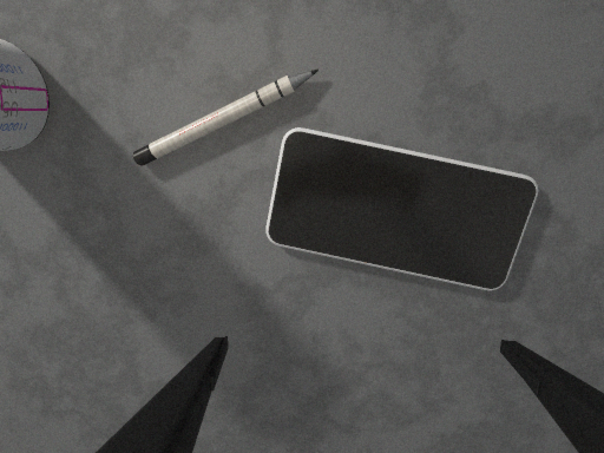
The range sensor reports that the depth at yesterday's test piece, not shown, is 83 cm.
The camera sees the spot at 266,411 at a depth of 31.2 cm.
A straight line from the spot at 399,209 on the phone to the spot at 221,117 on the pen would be 12 cm long.
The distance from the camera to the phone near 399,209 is 25.7 cm.
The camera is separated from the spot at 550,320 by 27.8 cm.
